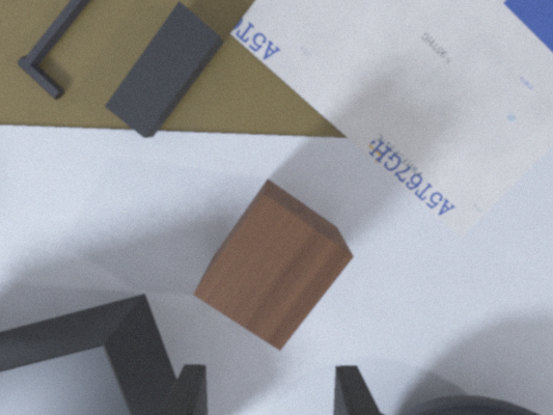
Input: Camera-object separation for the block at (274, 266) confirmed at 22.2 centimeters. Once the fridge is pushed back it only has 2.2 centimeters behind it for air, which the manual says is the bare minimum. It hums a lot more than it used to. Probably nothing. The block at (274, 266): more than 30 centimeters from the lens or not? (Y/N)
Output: N
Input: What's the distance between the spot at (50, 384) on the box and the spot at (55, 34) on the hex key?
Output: 21.5 centimeters
